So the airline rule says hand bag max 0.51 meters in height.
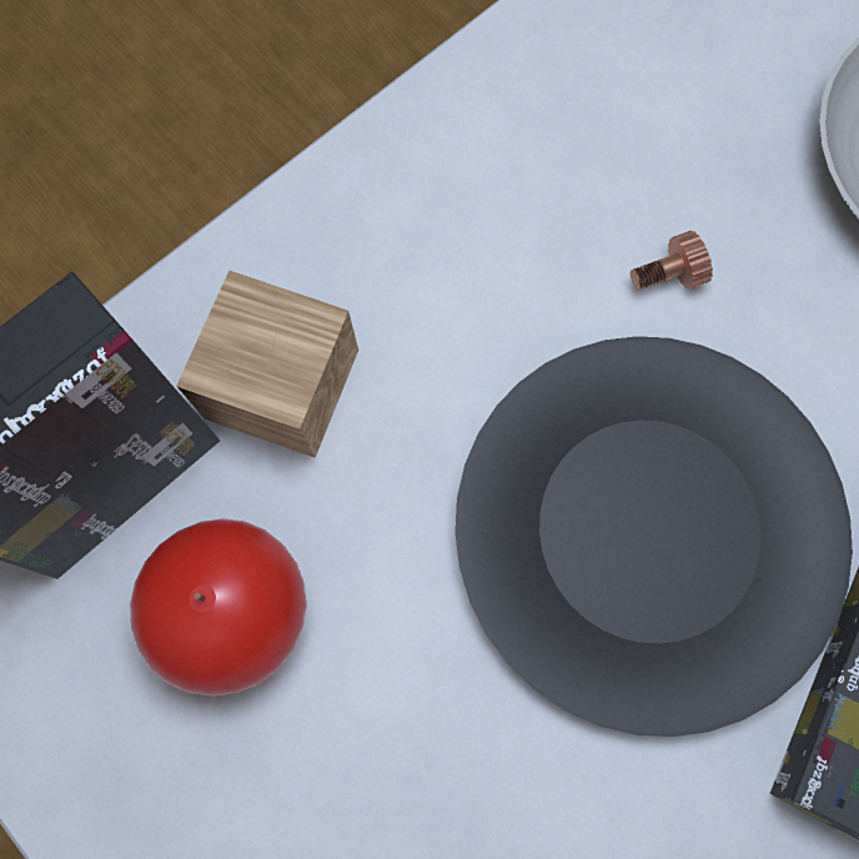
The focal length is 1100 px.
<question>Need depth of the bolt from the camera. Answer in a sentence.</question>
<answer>I'd estimate 0.569 meters.</answer>
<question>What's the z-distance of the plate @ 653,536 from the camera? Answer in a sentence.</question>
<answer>It's roughly 0.539 meters from the lens.</answer>
